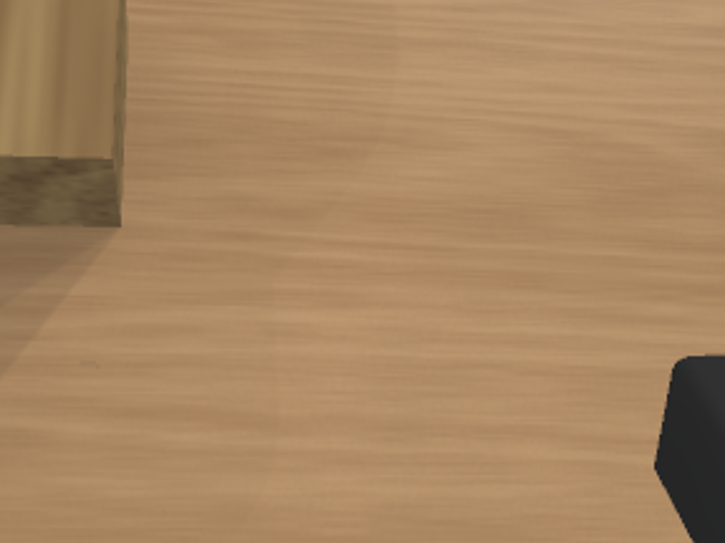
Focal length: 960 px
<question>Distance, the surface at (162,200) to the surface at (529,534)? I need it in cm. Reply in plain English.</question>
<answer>I get 7cm.</answer>
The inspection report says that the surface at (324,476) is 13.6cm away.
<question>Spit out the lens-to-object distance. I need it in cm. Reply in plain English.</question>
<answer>No need to estimate: it's 13.6cm.</answer>
